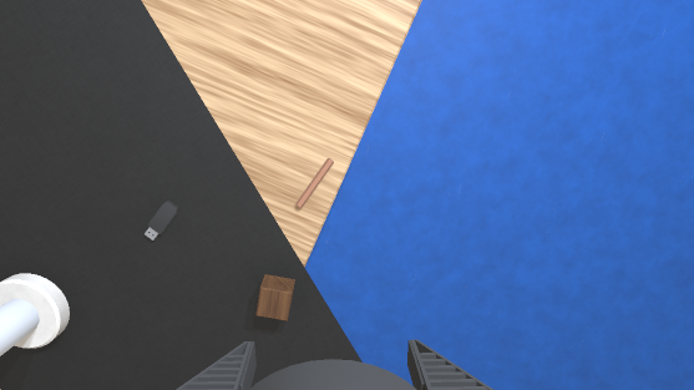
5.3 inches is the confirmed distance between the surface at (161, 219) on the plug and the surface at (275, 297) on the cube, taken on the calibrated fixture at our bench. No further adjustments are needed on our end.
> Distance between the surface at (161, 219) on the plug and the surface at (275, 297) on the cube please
5.3 inches
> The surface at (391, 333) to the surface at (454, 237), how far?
14.2 inches
